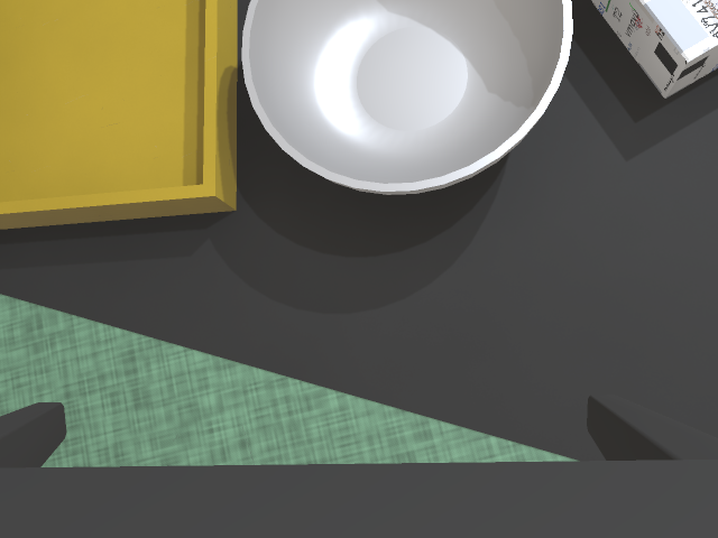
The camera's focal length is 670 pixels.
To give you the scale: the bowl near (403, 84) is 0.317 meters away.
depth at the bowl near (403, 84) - 0.317 meters
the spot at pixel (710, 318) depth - 0.278 meters
